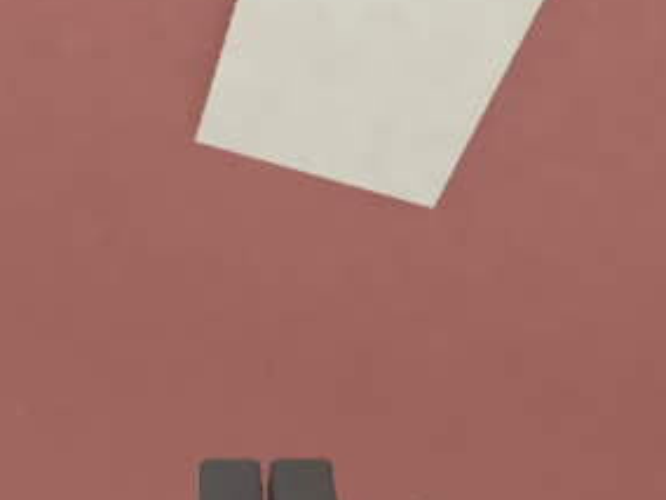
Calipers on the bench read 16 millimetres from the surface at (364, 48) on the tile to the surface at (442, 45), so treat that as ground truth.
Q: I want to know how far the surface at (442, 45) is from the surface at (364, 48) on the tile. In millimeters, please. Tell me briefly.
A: It comes to 16 millimetres.
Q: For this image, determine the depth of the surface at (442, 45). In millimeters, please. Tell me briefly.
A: The camera is 192 millimetres from the surface at (442, 45).
